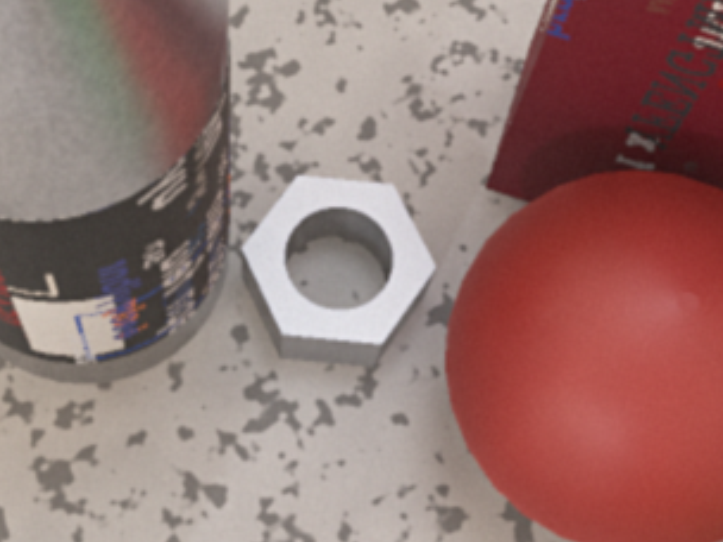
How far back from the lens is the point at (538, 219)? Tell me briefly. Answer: Maybe 26.6 centimeters.
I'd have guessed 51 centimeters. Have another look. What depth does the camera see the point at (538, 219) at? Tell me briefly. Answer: The point at (538, 219) sits about 26.6 centimeters away.
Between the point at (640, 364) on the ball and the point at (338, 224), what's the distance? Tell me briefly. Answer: Just about 8.4 centimeters.
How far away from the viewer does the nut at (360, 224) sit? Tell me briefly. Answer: About 30.9 centimeters.
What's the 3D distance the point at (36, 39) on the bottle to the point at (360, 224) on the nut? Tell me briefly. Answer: Roughly 12.6 centimeters in a straight line.
